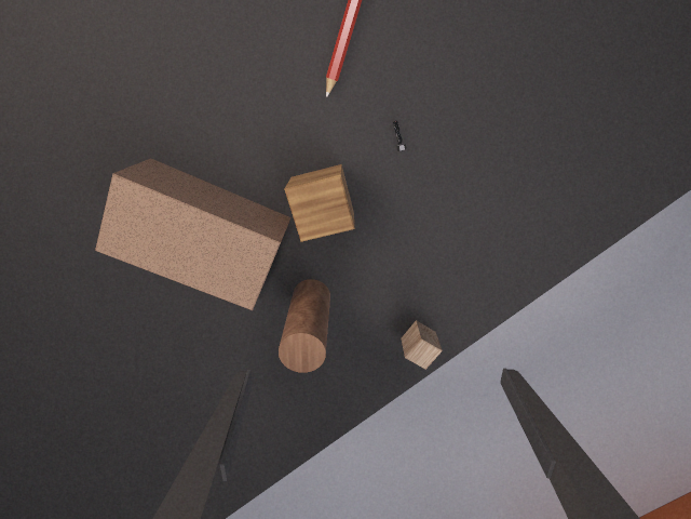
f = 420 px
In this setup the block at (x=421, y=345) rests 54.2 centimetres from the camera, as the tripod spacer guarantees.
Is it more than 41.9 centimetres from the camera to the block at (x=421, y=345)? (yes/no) yes
